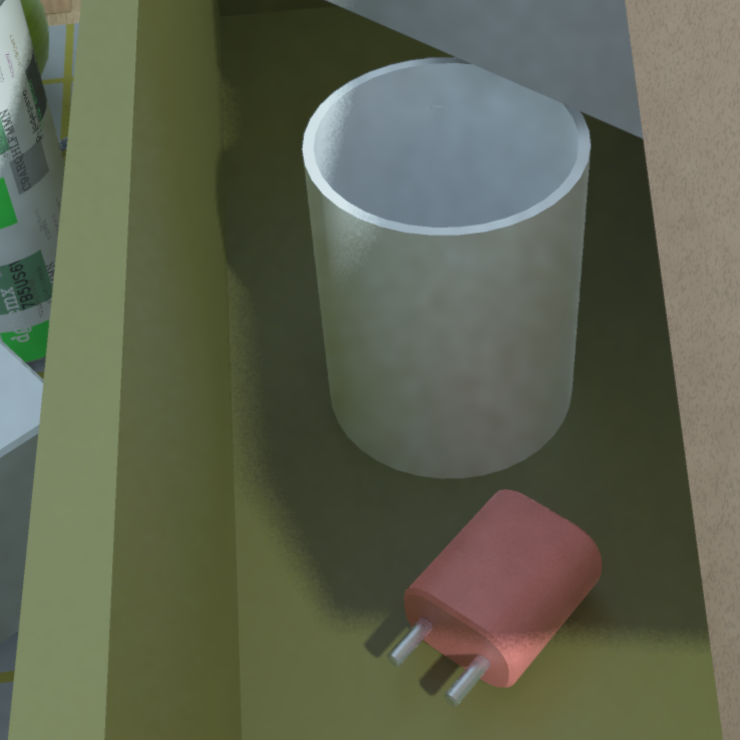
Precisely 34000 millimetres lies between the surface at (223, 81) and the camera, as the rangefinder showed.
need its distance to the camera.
It looks closer to 565 millimetres, so I'd double-check that 34000 millimetres.

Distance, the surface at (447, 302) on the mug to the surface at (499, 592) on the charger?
About 77 millimetres.

